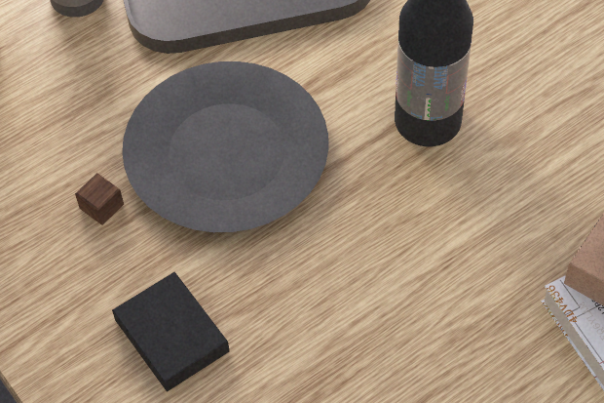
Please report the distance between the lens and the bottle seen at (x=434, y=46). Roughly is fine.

112 cm

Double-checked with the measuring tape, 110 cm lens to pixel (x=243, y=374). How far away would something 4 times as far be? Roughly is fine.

440 cm

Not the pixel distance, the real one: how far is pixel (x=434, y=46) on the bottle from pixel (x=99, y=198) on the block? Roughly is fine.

30 cm

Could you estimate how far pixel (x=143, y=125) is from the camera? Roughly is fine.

121 cm

